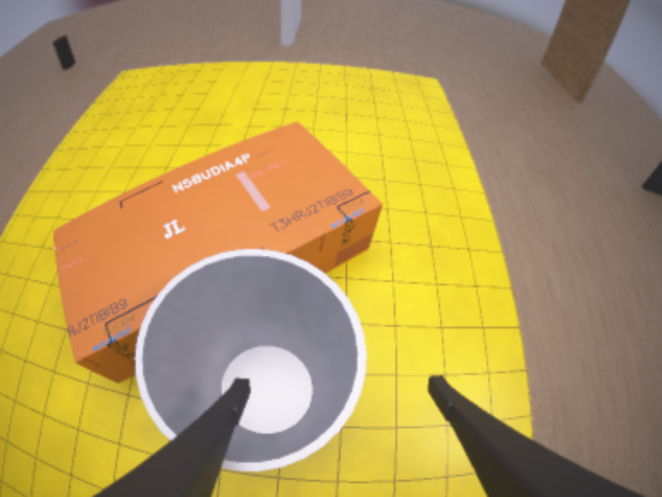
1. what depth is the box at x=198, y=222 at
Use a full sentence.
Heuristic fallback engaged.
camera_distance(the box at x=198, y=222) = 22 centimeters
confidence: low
The box at x=198, y=222 has a depth from the camera of 19.5 centimeters.
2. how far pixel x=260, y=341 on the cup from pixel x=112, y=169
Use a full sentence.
The 3D distance between pixel x=260, y=341 on the cup and pixel x=112, y=169 comes to 25.1 centimeters.
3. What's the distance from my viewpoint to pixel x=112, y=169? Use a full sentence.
The z-distance from the camera to pixel x=112, y=169 is 29.2 centimeters.
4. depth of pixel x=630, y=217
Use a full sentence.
The distance from the camera to pixel x=630, y=217 is 134.9 centimeters.
